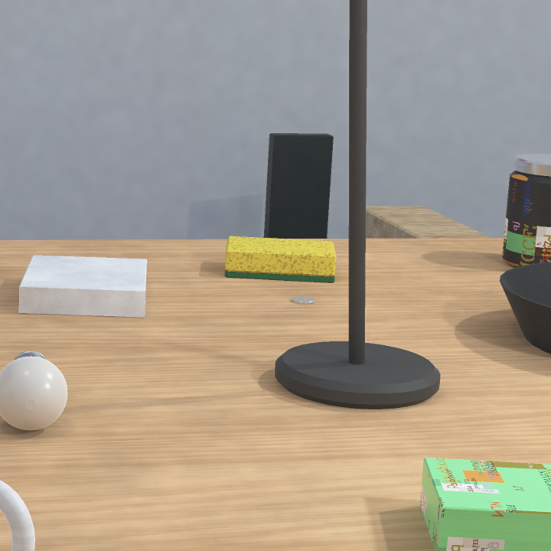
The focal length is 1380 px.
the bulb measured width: 4.6 centimeters
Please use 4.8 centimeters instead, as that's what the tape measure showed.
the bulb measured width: 4.8 centimeters
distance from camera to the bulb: 89.7 centimeters
